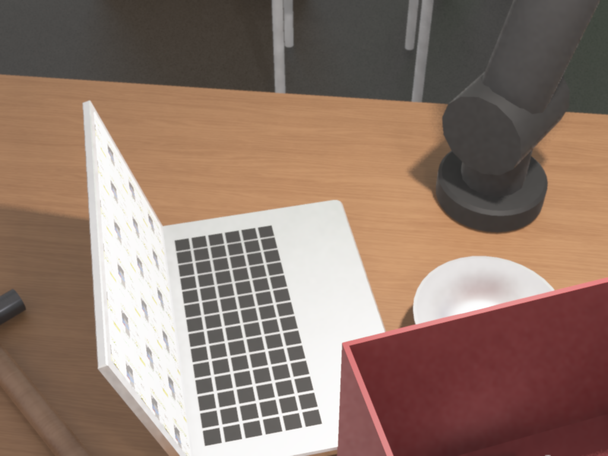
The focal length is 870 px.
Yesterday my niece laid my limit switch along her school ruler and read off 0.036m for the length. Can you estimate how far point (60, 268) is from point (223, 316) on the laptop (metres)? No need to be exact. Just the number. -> 0.2
